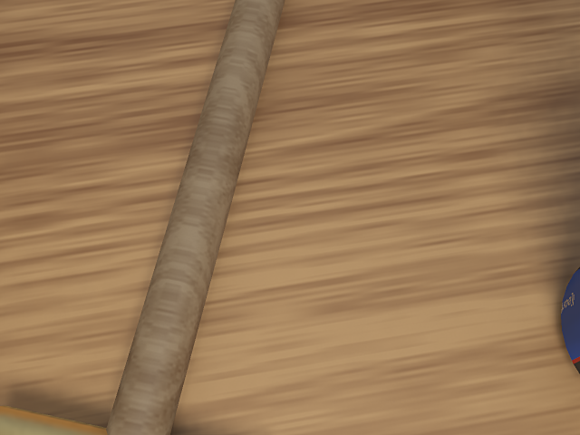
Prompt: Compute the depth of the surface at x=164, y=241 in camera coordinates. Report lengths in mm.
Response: About 291 mm.

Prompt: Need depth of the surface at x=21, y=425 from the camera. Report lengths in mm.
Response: About 256 mm.

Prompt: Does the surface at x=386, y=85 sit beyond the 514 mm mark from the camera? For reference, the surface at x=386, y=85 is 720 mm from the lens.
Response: Yes.

